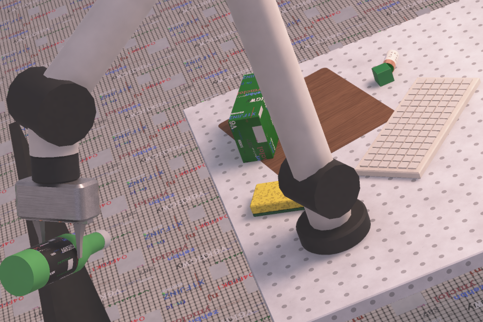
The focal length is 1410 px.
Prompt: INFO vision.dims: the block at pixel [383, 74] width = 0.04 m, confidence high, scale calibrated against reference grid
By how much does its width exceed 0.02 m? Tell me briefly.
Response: That would be 0.02 m.

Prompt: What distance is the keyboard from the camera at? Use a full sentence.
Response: Along the camera's viewing axis, the keyboard is 2.89 m out.

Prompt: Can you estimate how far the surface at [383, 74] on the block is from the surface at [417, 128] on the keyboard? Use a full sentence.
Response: The Euclidean distance from the surface at [417, 128] on the keyboard to the surface at [383, 74] on the block measures 0.24 m.

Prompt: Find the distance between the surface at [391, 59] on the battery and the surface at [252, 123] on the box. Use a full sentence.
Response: The 3D distance between the surface at [391, 59] on the battery and the surface at [252, 123] on the box comes to 0.39 m.

